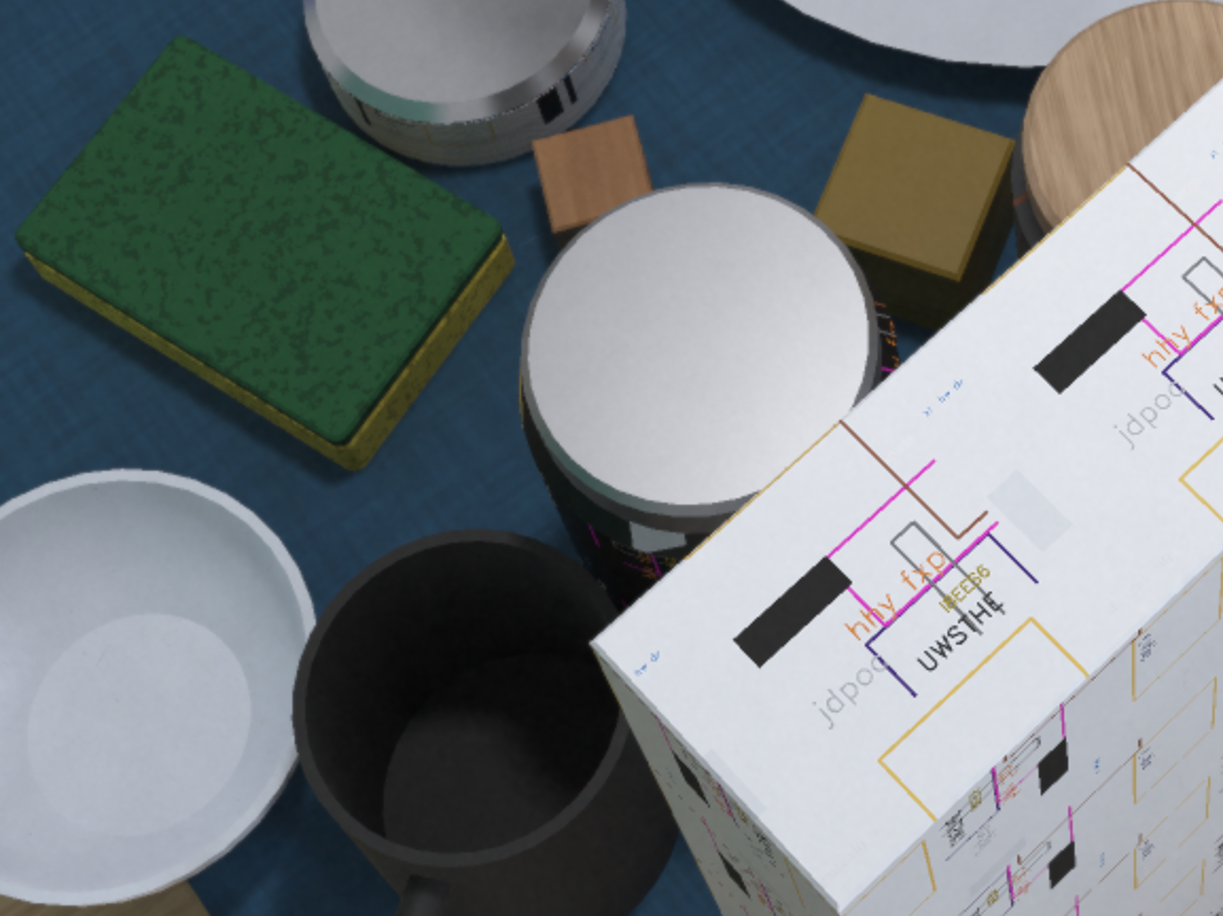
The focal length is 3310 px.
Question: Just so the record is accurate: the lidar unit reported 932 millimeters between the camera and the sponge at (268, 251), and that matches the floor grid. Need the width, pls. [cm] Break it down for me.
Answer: Distance from the camera = 93.2 cm, as given
Edges: (188, 369), (341, 127)
Apparent size = √((341 - 188)² + (369 - 127)²) = 286 px
Real size = distance from the camera · apparent size / focal length = 93.2 · 286 / 3310 = 8.1 cm
